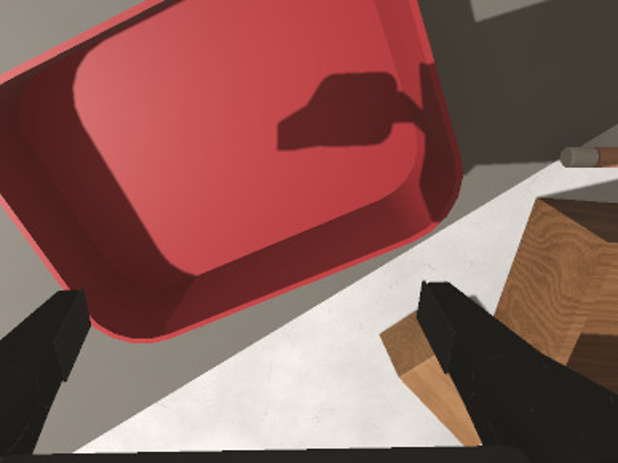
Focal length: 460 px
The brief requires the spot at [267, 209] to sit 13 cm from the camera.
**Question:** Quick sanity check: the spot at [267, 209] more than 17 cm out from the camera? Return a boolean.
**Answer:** true

